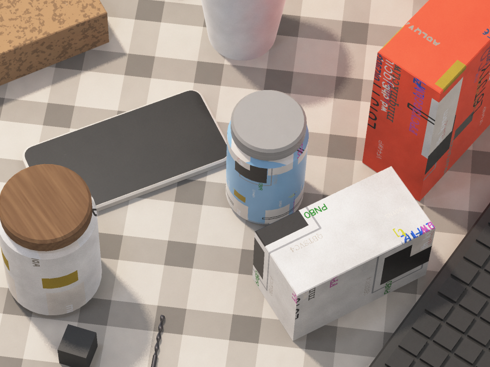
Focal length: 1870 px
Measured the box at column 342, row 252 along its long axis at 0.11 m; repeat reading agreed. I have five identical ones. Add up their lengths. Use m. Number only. 0.55
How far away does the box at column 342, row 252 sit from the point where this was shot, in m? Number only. 1.09
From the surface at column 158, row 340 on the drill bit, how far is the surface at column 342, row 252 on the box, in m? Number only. 0.12
